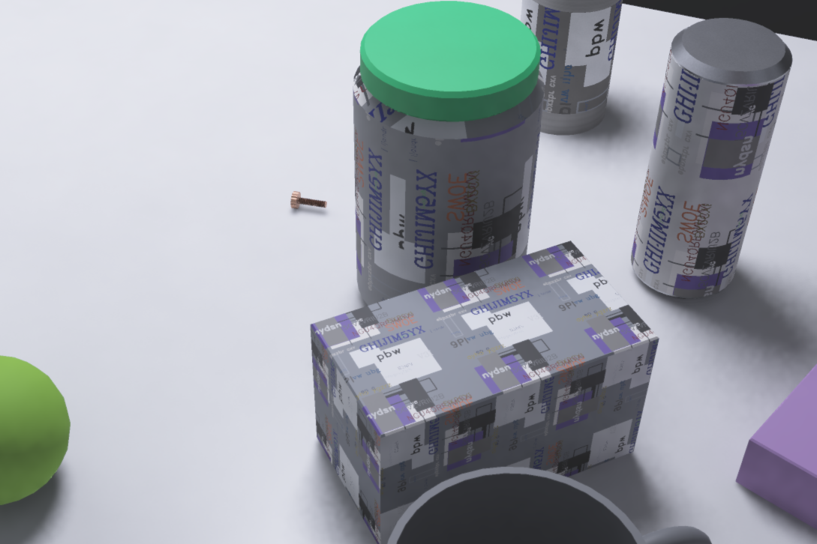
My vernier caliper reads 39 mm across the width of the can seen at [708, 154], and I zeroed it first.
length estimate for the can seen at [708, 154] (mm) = 104
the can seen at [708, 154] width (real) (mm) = 39
